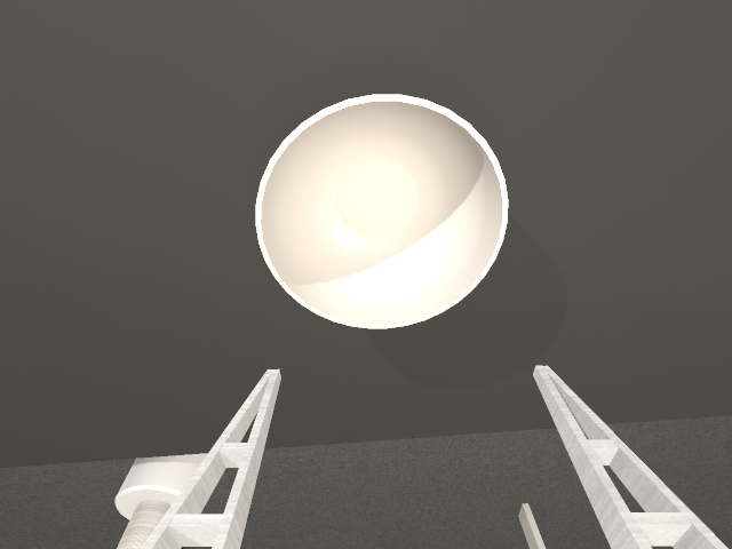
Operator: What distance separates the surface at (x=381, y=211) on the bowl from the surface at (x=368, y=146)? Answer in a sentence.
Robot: I get 1.7 in.
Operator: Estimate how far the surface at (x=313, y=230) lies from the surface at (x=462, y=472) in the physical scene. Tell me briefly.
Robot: 74.5 in
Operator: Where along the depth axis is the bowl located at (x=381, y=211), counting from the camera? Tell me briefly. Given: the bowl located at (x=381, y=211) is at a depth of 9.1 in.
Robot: Depth: 9.1 in.
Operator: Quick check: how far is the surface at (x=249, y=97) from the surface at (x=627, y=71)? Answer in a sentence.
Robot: It comes to 8 in.
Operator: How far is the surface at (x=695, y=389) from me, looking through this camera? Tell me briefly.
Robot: Depth: 13.2 in.
